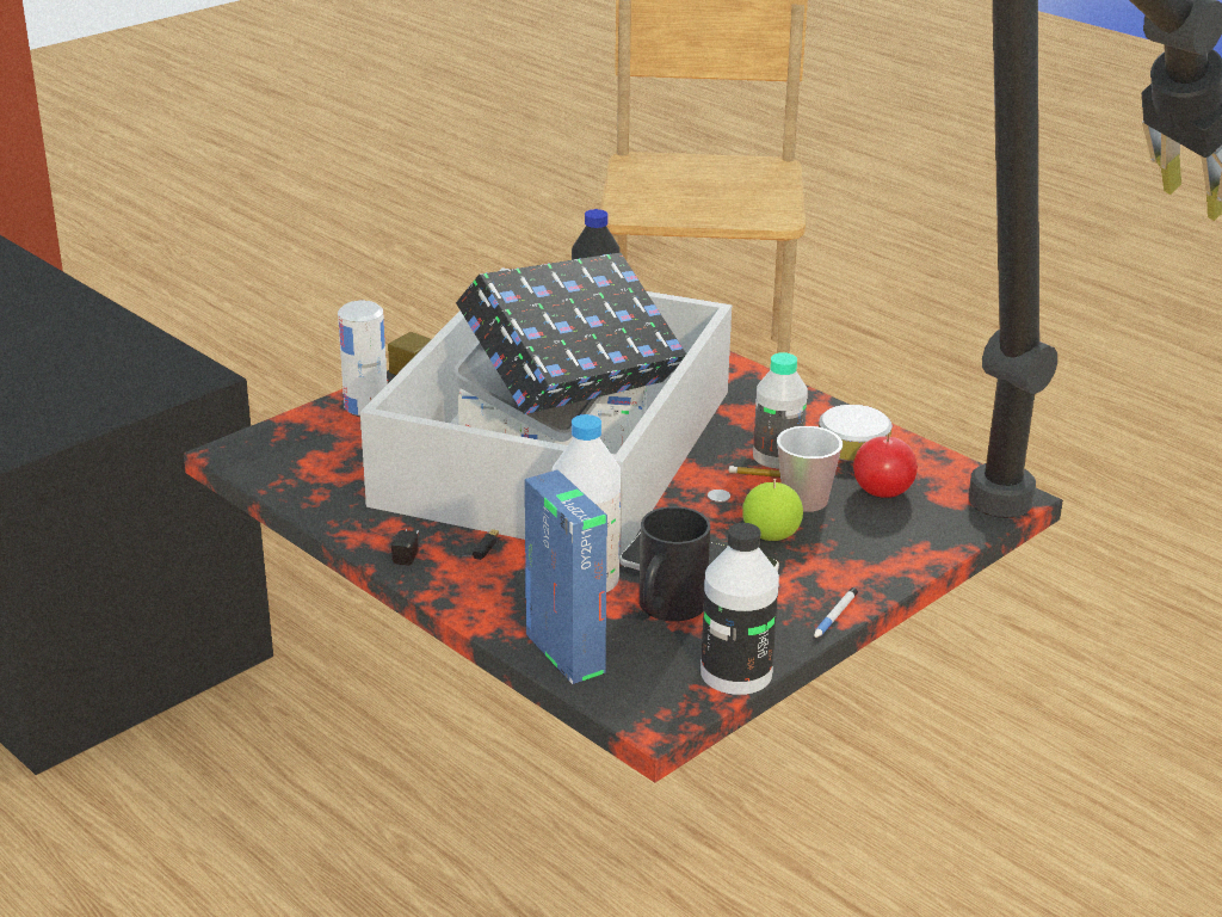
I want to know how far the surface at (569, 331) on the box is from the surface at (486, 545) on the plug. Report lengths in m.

0.26 metres

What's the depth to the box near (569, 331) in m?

2.06 metres

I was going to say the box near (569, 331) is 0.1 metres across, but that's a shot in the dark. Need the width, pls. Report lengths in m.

0.16 metres

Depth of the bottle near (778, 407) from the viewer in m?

2.11 metres

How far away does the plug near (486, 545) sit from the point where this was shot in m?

1.98 metres

